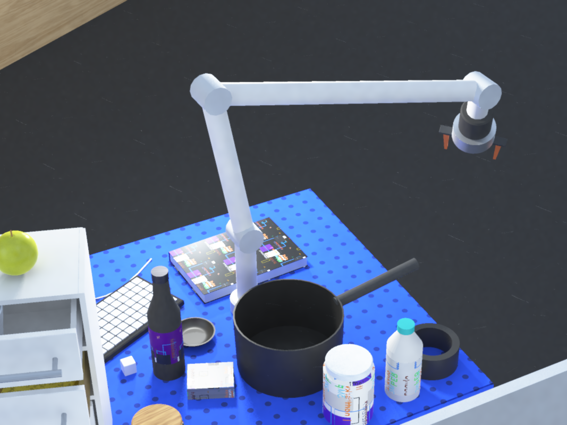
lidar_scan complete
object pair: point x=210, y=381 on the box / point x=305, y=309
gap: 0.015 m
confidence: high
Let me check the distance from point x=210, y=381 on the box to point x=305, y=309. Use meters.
0.015 m can't be right. It looks like about 0.24 m.
